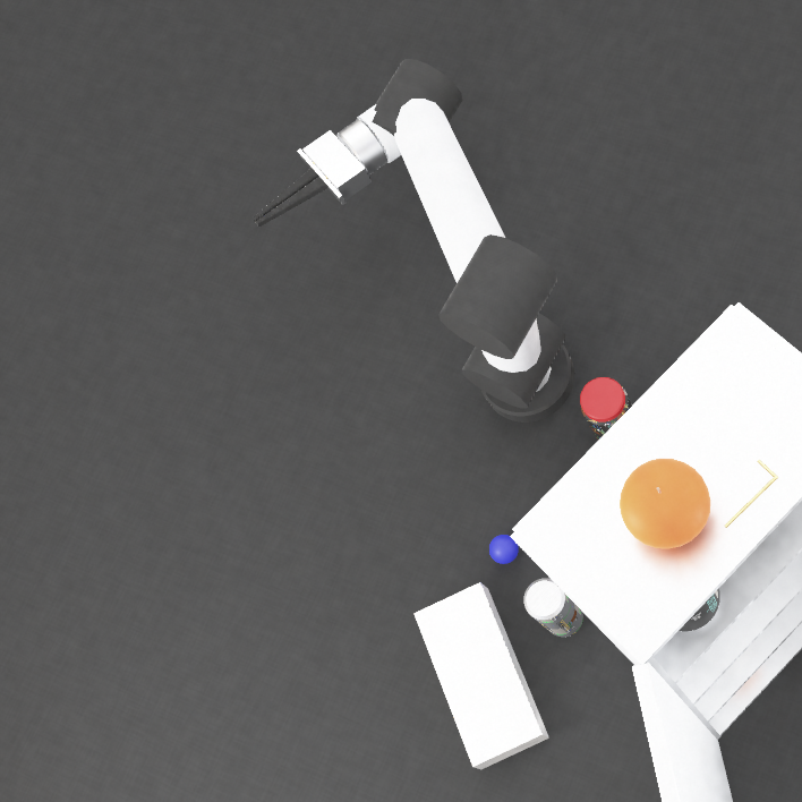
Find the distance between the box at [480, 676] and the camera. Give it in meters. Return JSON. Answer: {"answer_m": 1.751}
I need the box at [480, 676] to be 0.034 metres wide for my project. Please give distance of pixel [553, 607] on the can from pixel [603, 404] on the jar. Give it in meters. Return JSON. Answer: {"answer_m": 0.27}
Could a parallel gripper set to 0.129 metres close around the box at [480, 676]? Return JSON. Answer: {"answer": true}
